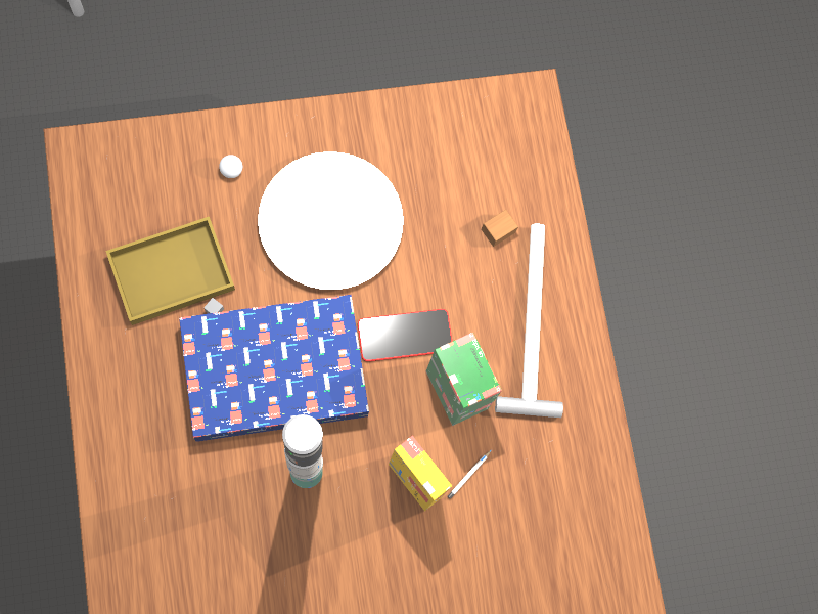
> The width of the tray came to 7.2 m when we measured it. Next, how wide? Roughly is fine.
It looks closer to 0.2 m, so I'd double-check that 7.2 m.
